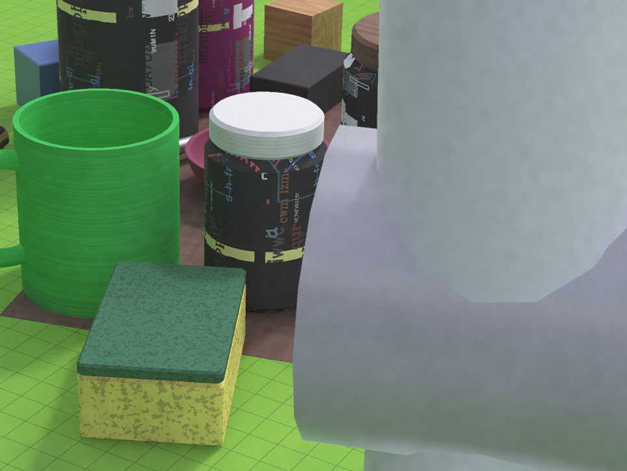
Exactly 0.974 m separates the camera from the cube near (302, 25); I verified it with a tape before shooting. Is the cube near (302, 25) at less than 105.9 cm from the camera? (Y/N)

Y

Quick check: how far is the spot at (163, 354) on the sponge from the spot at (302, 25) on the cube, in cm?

43.2 cm

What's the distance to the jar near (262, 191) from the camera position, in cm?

65.7 cm

